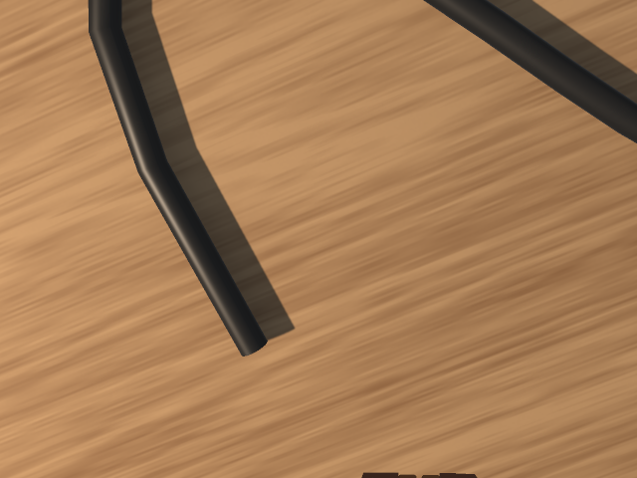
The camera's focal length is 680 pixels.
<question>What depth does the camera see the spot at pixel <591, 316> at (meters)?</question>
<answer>0.154 metres</answer>
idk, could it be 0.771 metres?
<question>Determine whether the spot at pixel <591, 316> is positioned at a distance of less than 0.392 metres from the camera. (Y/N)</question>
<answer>Y</answer>
